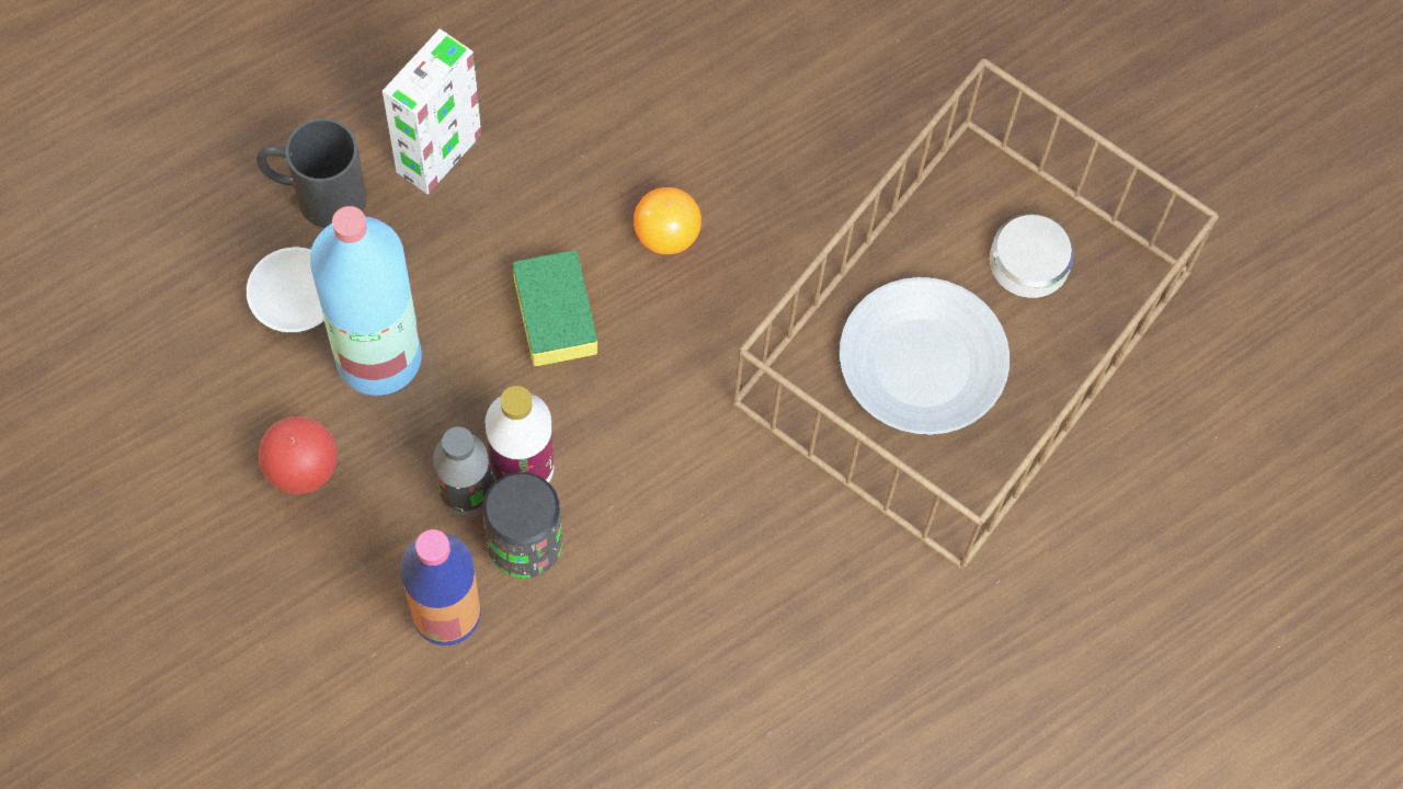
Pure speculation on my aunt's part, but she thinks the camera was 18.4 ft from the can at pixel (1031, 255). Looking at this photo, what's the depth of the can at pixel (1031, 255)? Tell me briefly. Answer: Close to 8.5 ft.
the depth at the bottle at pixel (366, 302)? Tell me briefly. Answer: Looks like 7.7 ft.
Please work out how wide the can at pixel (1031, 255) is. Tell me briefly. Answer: 0.3 ft wide.
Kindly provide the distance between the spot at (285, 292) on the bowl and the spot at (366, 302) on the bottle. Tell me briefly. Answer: Approximately 0.9 ft.
